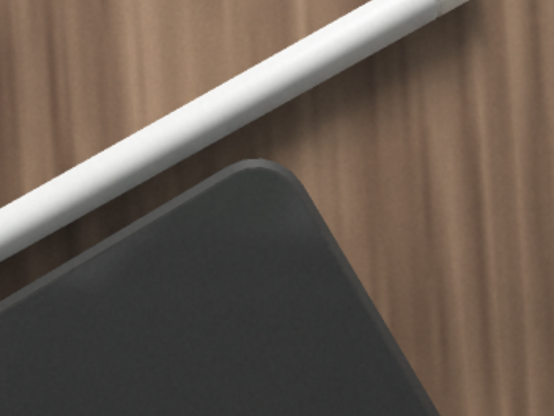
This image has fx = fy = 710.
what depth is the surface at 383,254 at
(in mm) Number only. 136
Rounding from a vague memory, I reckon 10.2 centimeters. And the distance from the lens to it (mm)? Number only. 136
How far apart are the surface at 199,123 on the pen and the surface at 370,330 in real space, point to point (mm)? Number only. 46
